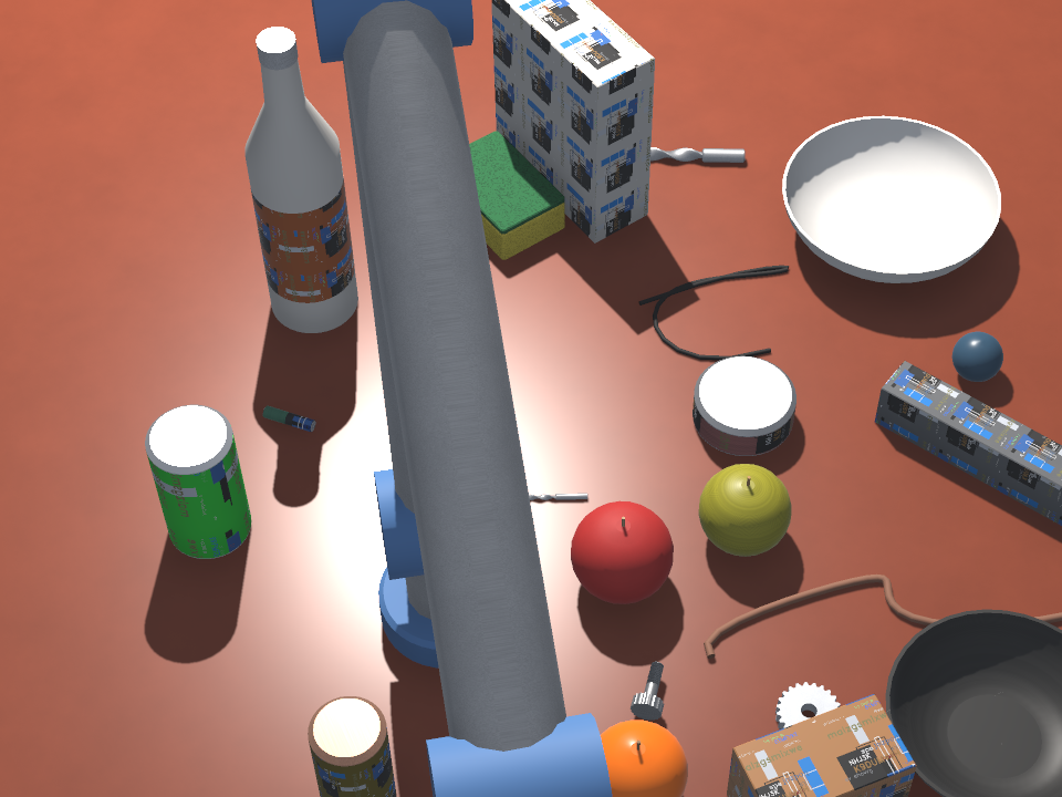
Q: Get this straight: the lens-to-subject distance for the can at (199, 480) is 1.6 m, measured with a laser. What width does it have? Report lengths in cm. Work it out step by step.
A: Distance from the camera = 160.0 cm (from the question)
Opposite edges: (157, 493), (240, 470)
Size in pixels = √((240 - 157)² + (493 - 470)²) = 86 px
Focal length ≈ 2000 px
Physical size = distance from the camera × size in pixels / focal length = 160.0 × 86 / 2000 = 6.9 cm
